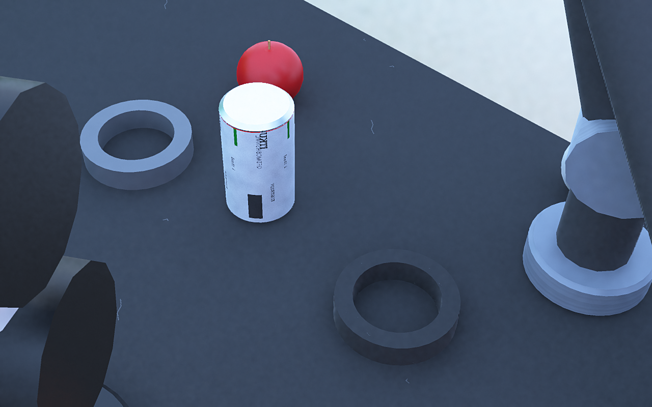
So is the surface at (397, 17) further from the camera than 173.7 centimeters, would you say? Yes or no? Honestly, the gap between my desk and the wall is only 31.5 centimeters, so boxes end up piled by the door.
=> No
